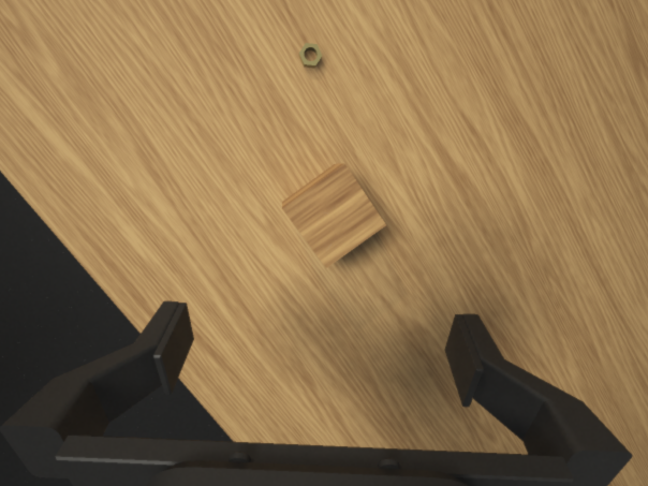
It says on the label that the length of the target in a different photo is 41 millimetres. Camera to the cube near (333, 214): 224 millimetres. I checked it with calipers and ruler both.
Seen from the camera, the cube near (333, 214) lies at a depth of 224 millimetres.
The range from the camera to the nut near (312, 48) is 242 millimetres.
